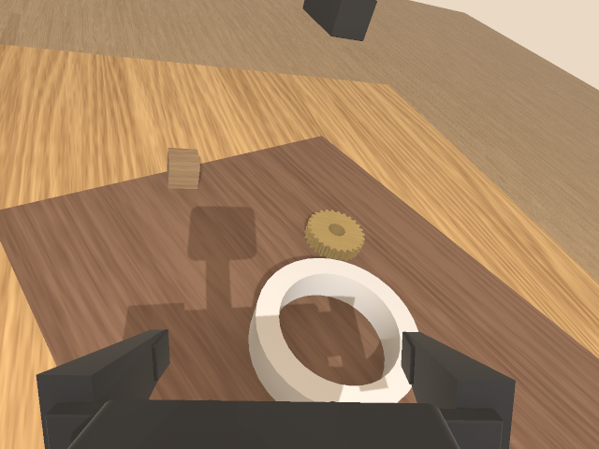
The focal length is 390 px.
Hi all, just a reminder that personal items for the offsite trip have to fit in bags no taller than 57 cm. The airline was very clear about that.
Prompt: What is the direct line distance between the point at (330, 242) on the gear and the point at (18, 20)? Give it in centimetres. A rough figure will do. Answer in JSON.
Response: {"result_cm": 223}

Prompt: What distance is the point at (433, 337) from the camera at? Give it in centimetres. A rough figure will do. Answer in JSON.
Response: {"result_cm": 28}

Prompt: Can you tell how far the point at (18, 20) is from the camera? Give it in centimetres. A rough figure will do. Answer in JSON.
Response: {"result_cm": 181}

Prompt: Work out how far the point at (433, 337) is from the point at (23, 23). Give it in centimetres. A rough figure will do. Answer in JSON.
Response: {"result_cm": 228}

